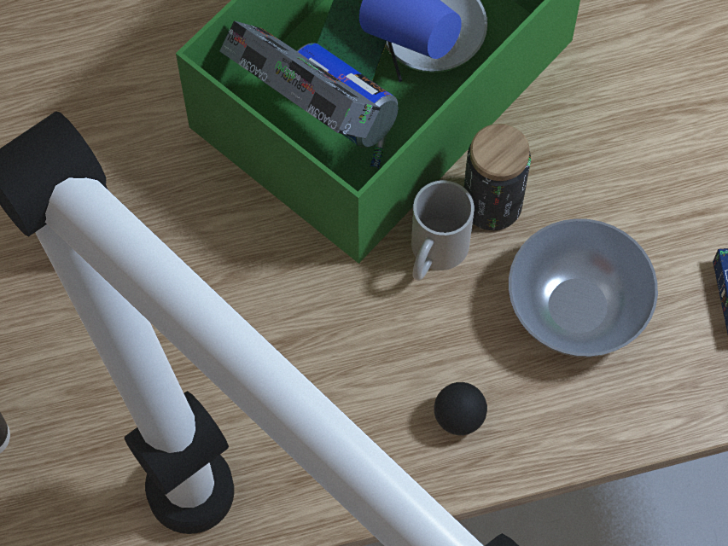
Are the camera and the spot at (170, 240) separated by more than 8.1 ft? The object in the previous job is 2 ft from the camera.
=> no
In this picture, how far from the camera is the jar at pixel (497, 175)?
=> 6.5 ft
